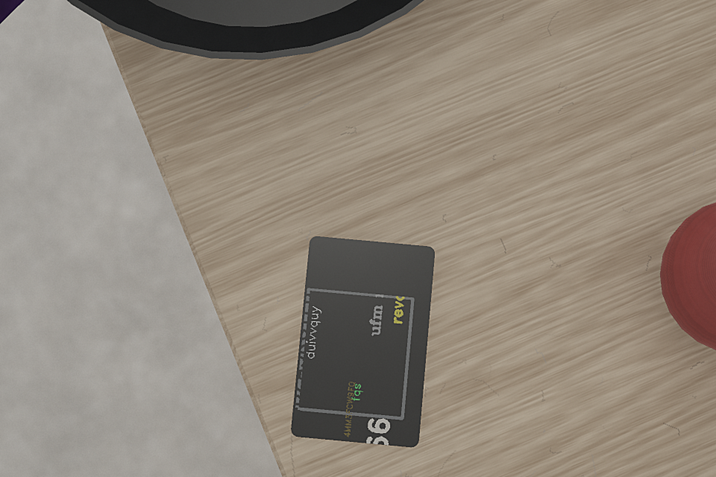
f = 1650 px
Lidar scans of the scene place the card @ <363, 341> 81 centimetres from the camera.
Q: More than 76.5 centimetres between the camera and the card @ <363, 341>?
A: yep
